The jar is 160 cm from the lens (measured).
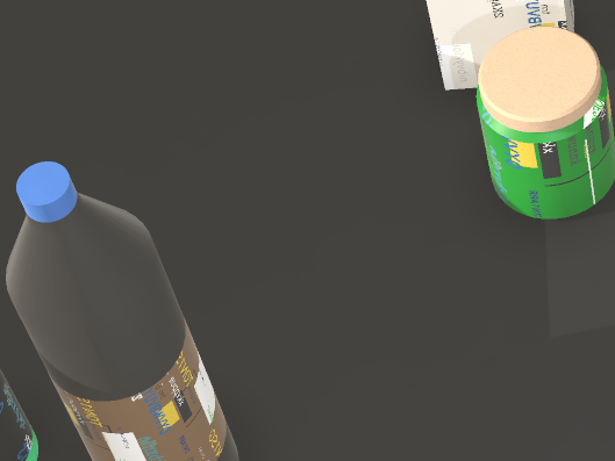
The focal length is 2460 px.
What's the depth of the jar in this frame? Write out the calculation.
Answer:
Distance from the camera = 160.0 cm (from the question)
So the depth is 160.0 cm.
